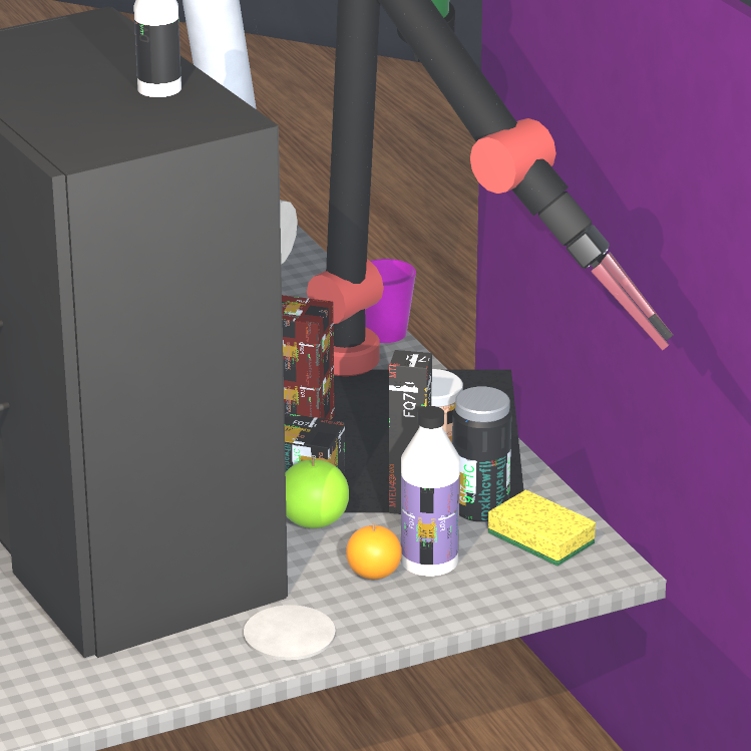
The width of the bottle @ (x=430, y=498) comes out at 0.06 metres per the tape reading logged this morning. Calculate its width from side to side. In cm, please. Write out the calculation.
Physical span ≈ 6.0 cm (your figure)
Answer: 6.0 cm
